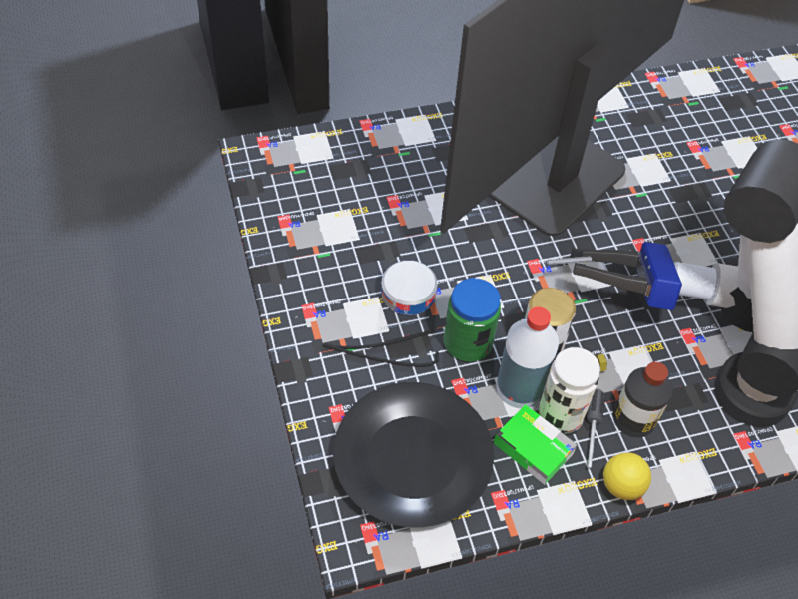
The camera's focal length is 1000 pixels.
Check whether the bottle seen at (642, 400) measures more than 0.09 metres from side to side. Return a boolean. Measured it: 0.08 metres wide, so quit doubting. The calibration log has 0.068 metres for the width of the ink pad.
false
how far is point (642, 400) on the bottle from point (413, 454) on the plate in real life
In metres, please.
0.43
